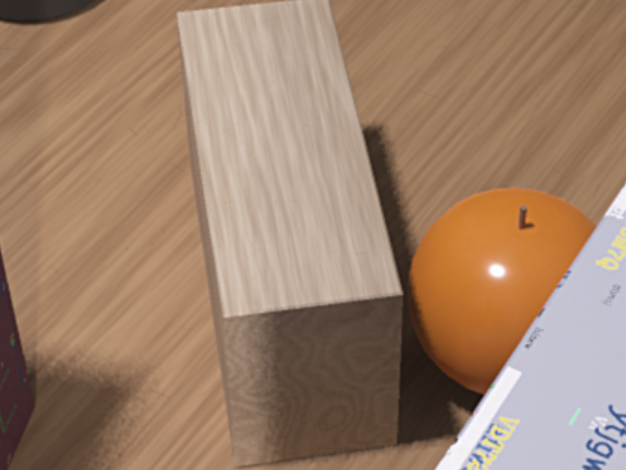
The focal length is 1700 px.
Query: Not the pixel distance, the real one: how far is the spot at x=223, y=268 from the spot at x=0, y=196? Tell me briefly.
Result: roughly 17.6 centimetres
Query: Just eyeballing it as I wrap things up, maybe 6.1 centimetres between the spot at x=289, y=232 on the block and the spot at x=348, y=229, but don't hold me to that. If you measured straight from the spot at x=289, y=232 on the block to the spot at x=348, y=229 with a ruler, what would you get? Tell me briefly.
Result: Roughly 2 centimetres.
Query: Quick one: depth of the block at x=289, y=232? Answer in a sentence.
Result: That's 57.9 centimetres.
